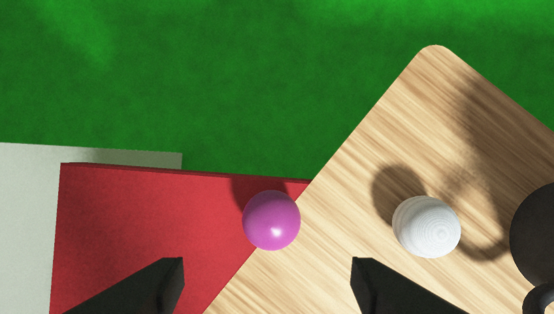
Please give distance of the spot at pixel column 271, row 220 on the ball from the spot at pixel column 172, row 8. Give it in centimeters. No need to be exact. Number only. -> 104
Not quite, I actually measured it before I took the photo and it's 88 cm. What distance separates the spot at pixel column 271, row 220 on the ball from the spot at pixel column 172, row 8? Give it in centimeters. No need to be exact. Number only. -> 88
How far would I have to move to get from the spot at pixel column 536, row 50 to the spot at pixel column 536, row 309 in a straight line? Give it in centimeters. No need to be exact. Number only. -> 96
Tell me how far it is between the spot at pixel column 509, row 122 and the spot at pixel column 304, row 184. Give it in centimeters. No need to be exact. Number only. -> 13
